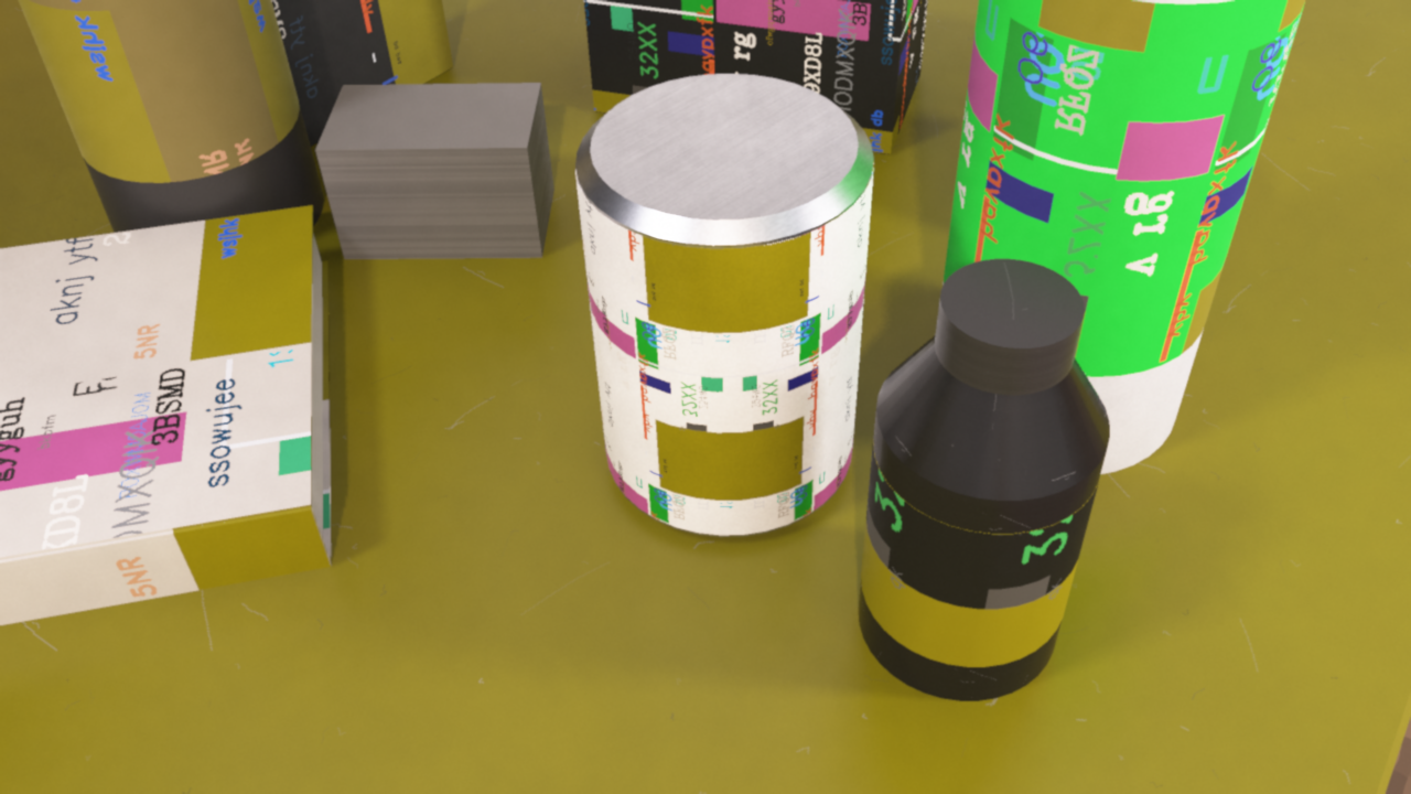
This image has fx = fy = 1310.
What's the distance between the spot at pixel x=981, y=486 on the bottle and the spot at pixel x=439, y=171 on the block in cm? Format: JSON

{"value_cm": 24.4}

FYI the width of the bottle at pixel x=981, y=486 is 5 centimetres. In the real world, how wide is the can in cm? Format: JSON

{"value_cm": 7}

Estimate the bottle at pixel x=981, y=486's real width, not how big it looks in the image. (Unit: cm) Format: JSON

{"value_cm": 5}

